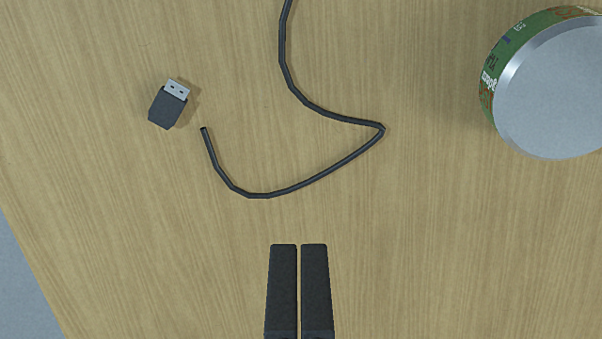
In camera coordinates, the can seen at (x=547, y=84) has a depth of 25.8 centimetres.
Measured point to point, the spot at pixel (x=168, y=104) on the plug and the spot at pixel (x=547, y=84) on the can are 21.9 centimetres apart.
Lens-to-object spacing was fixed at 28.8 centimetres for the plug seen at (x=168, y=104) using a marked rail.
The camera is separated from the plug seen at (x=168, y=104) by 28.8 centimetres.
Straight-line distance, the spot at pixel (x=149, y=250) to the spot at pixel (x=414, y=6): 24.8 centimetres.
